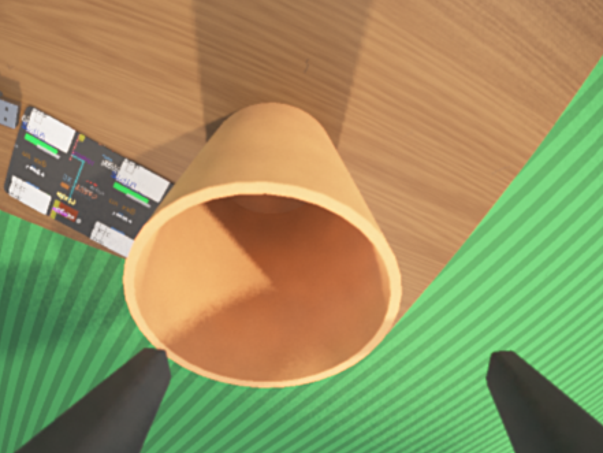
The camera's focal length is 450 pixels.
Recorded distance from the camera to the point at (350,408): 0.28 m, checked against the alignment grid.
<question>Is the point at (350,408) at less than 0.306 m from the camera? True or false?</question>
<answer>True</answer>
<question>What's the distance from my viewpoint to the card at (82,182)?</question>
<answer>That's 0.177 m.</answer>
